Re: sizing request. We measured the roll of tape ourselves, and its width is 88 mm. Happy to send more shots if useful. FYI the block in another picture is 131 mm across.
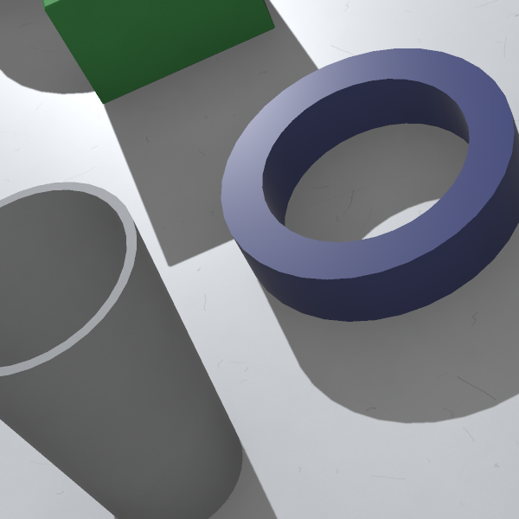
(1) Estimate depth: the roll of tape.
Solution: 405 mm.
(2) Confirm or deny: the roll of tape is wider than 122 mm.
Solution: No.
